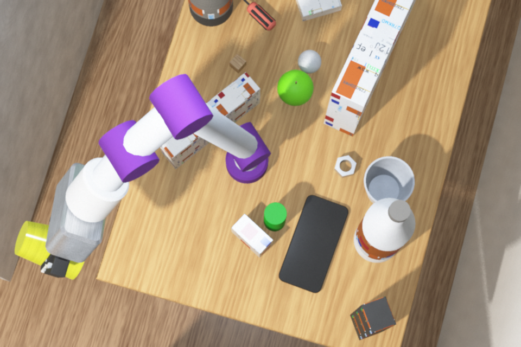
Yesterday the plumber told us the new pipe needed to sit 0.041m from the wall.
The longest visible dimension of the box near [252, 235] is 0.07m.
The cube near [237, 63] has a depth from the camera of 1.93m.
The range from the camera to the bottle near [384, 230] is 1.67m.
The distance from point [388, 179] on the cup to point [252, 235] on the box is 0.25m.
